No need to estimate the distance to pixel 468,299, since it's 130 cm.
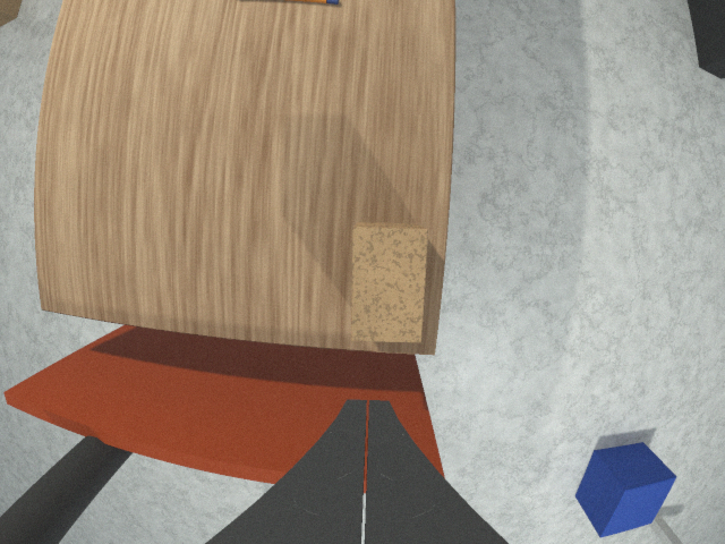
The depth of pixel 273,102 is 37.5 cm.
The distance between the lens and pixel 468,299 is 130 cm.
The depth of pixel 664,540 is 124.8 cm.
